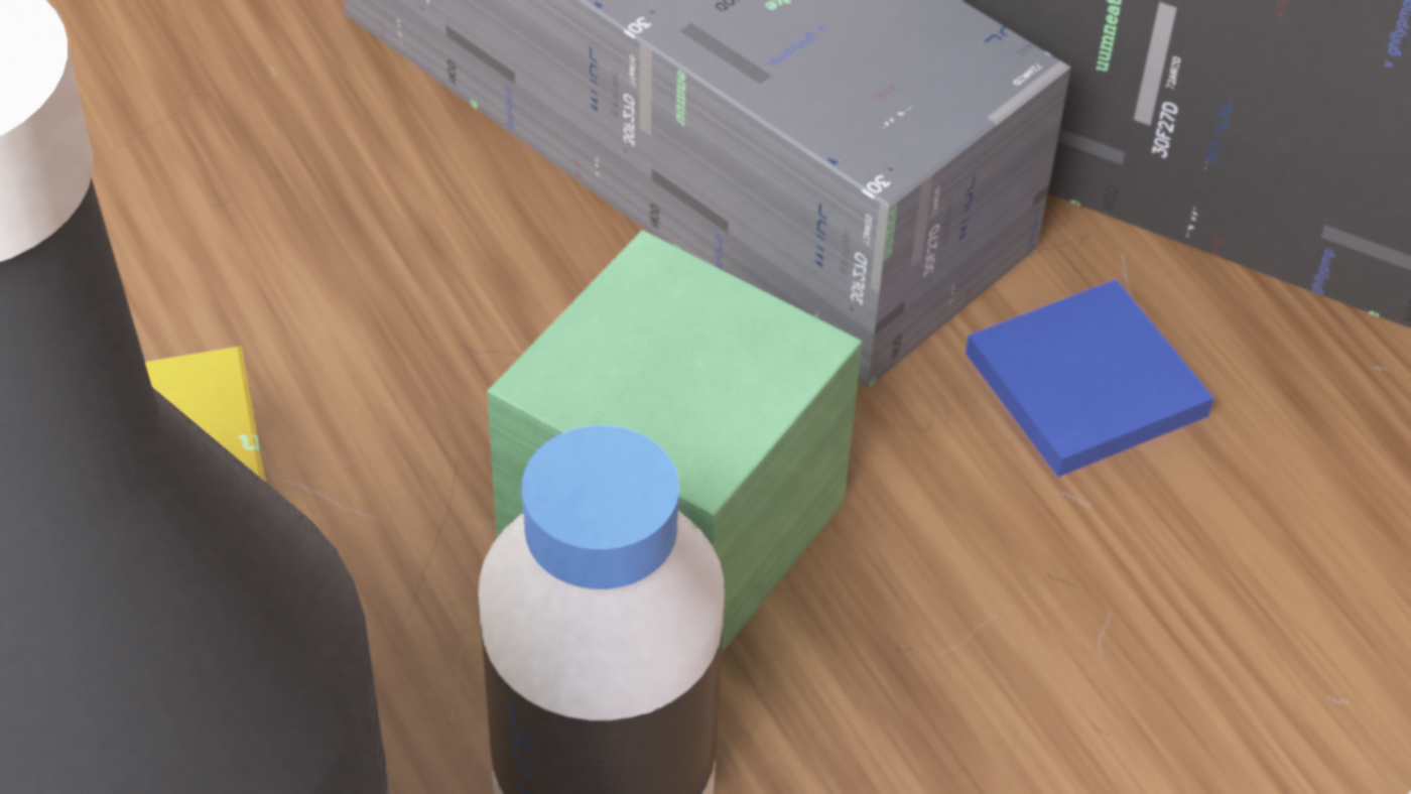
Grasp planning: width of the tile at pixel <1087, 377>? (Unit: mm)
Looks like 47mm.
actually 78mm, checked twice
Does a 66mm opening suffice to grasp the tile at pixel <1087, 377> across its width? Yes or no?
no
